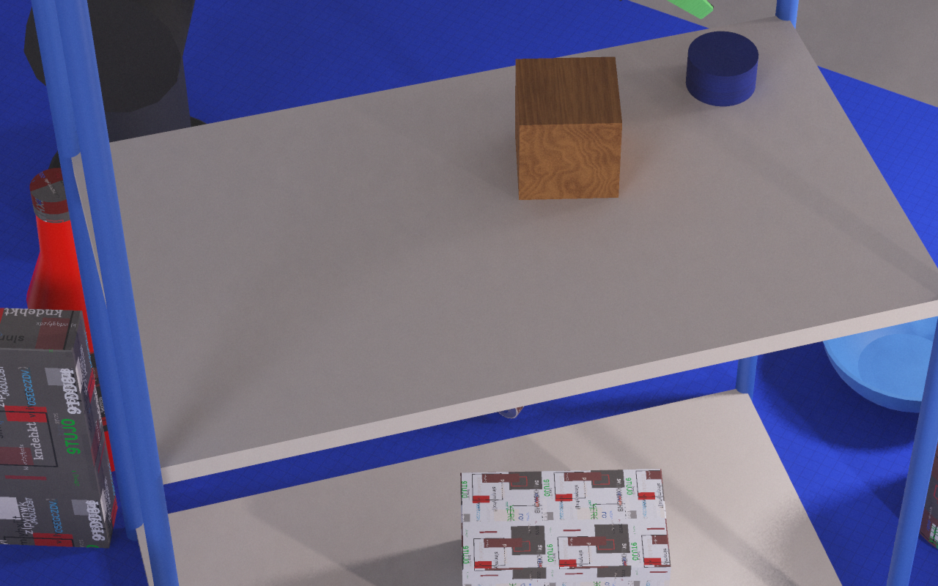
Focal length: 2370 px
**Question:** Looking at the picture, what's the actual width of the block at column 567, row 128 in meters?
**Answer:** 0.05

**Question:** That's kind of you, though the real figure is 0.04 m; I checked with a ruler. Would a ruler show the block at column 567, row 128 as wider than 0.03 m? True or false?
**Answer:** True

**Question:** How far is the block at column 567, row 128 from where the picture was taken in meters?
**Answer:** 0.89

